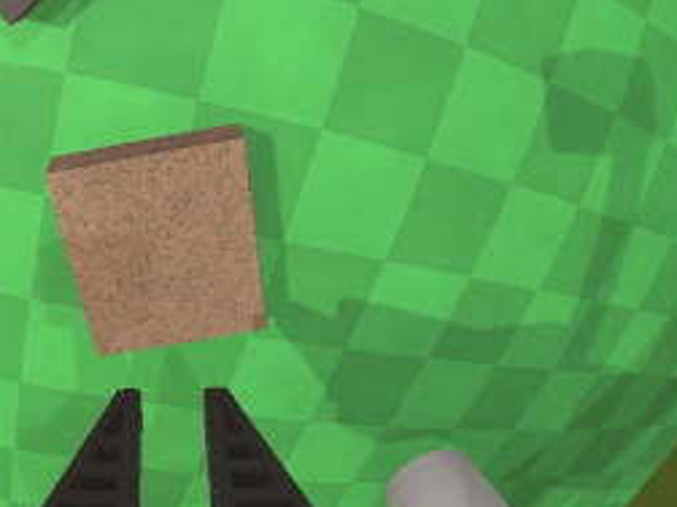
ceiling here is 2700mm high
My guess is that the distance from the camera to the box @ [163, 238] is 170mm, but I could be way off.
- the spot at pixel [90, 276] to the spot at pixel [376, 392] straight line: 166mm
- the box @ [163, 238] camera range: 201mm
